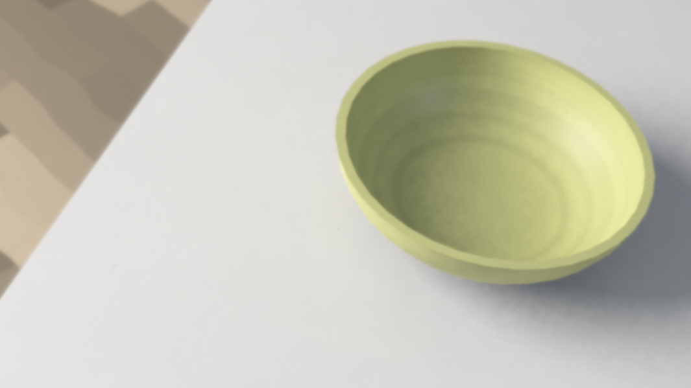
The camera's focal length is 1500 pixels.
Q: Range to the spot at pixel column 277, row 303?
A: Approximately 42.2 centimetres.
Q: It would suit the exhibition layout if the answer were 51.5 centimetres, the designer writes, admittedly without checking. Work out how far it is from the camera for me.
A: Approximately 42.2 centimetres.
